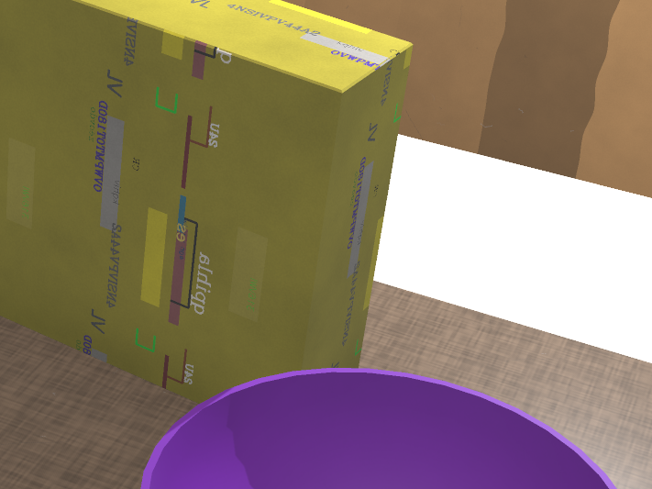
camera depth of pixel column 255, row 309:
67.9 centimetres.
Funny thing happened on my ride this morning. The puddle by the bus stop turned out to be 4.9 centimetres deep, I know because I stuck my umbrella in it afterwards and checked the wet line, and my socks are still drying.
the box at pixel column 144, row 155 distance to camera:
67.5 centimetres.
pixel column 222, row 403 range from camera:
62.9 centimetres.
